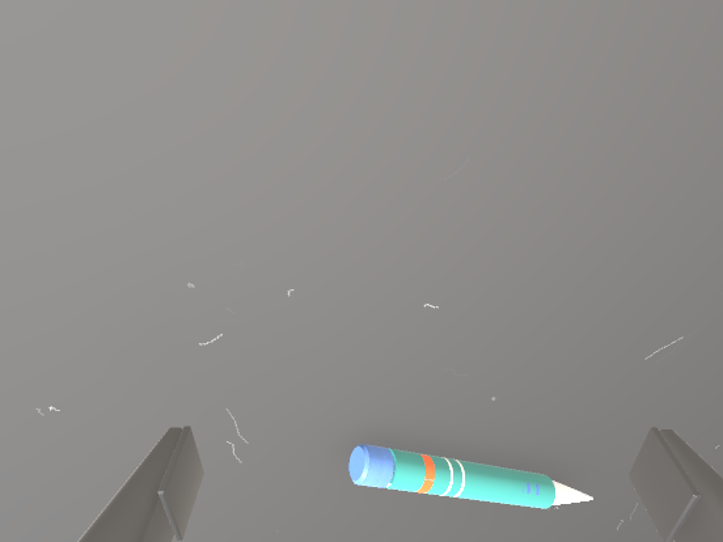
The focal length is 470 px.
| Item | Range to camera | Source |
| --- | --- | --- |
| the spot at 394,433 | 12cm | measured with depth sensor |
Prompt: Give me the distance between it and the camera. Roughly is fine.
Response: 12cm.

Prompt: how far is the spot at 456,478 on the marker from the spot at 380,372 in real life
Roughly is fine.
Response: ~4cm.

